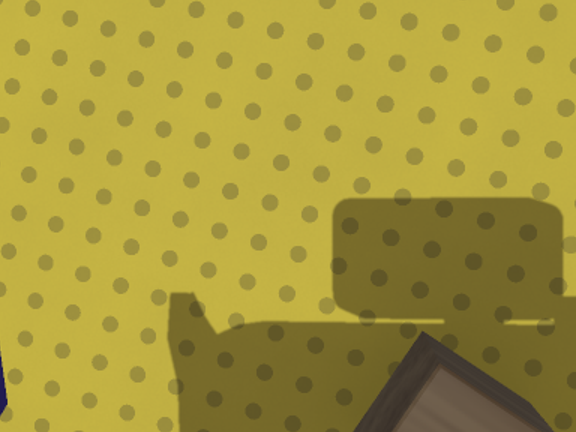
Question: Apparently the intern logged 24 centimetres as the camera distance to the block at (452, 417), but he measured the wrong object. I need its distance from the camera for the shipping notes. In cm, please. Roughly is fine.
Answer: 15 centimetres or so.

